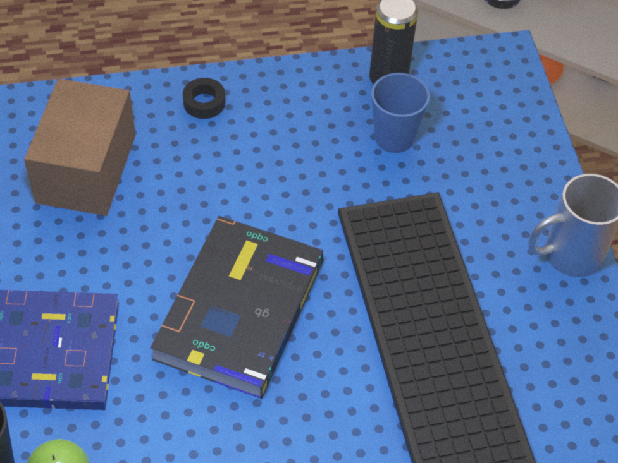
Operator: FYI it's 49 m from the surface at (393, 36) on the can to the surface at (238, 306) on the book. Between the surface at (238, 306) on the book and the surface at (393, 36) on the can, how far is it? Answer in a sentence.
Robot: I think there's been a mix-up: it looks like 0.41 m, not 49 m.
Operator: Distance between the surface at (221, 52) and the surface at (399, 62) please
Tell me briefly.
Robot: ~1.41 m
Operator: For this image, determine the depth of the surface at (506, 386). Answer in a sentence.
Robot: It's about 1.38 m away.
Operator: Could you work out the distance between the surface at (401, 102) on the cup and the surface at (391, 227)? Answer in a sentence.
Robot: That's roughly 0.18 m.
